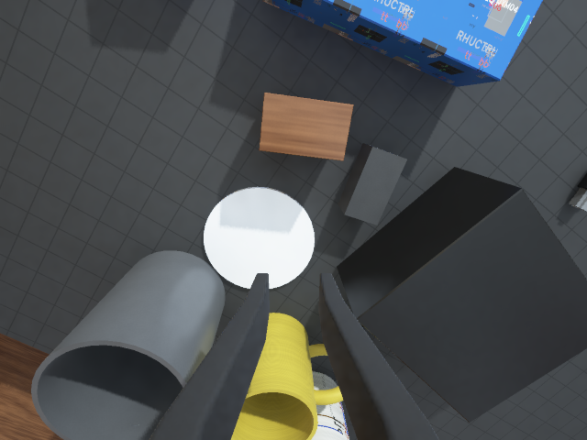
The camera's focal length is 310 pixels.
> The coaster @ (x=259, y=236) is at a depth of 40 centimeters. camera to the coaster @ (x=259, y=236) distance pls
According to the information above, 40 centimeters.
